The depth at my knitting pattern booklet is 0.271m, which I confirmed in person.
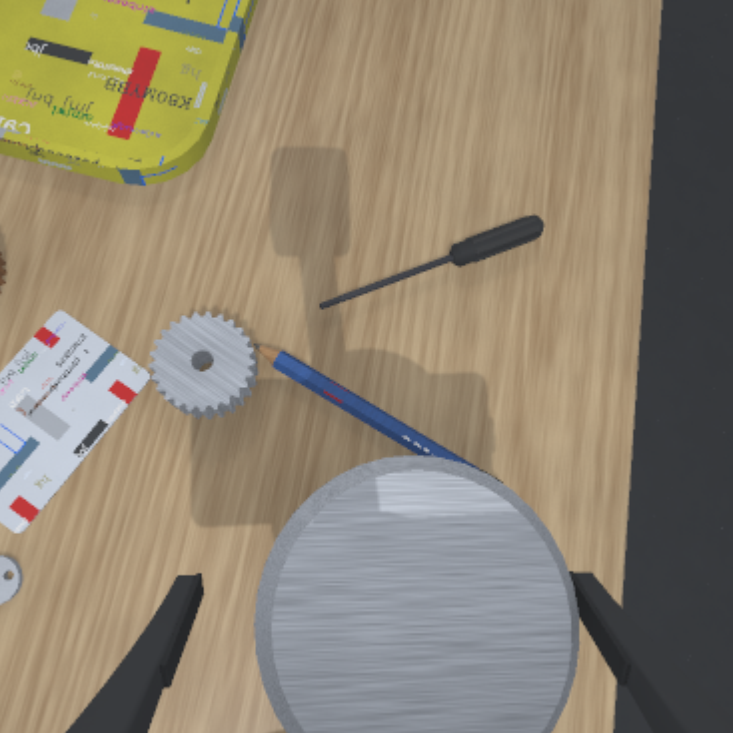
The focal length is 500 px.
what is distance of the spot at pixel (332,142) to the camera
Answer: 0.27m.
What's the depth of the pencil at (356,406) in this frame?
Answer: 0.221m.
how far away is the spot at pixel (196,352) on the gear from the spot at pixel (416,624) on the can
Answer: 0.148m.
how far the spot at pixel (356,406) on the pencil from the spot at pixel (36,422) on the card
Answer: 0.139m.
